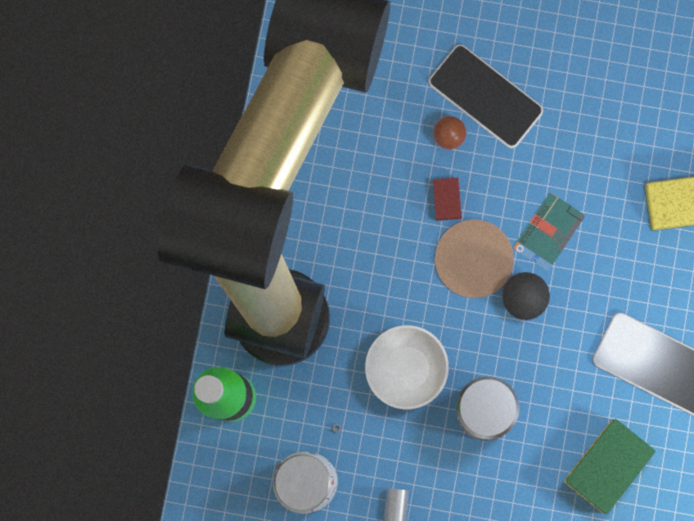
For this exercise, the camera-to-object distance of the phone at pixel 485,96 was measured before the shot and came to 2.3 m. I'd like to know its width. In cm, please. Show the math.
Depth = 230.0 cm (given)
Edge pixels: (469, 116), (502, 75)
Size in the image = sqrt((502 - 469)**2 + (116 - 75)**2) = 53 px
Focal length ~ 1820 px
True size = depth * size in the image / focal length = 230.0 * 53 / 1820 = 6.7 cm
